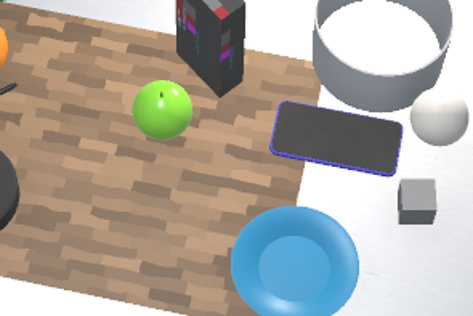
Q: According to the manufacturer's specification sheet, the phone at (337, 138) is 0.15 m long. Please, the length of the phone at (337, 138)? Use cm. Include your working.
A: Real size = 15.0 cm (given)
So the length is 15.0 cm.
